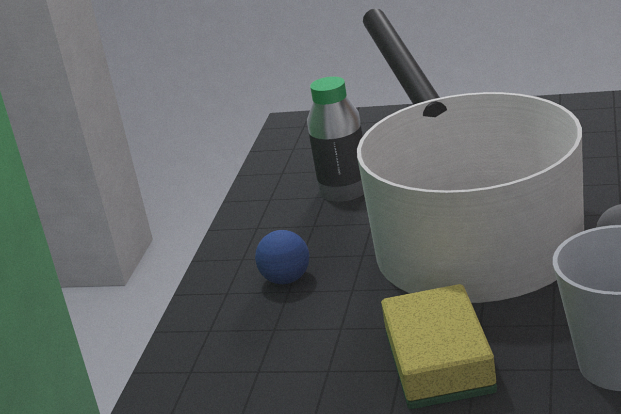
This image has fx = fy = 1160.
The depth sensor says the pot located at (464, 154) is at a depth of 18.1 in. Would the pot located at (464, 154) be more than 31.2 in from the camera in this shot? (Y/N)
N
